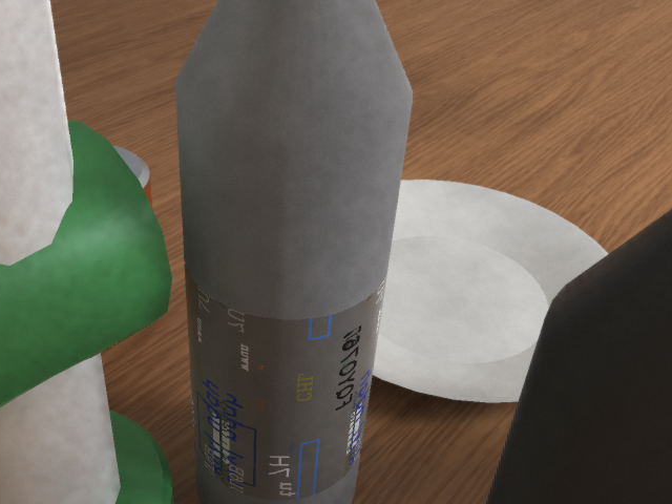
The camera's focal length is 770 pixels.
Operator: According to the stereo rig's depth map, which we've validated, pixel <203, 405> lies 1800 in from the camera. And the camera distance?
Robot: 1800 in can't be right. It looks like about 13.8 in.
